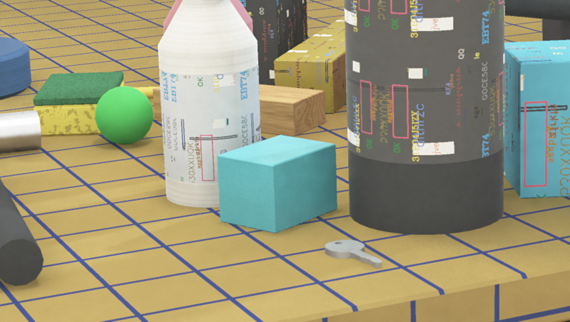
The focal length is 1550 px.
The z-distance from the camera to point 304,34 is 1306mm.
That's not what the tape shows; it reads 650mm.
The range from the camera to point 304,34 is 650mm.
